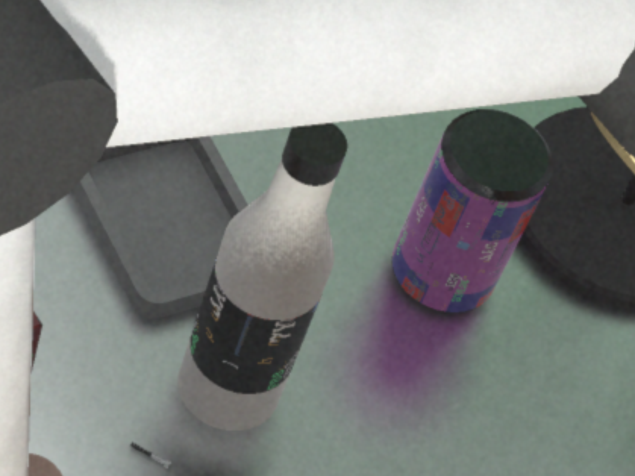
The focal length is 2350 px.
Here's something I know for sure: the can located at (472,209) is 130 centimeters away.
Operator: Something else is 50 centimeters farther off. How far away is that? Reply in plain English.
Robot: It works out to 180 centimeters.
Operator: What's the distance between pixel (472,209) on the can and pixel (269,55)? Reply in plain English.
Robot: Straight line: 58.6 centimeters.
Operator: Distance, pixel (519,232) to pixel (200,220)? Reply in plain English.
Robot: It comes to 18.8 centimeters.
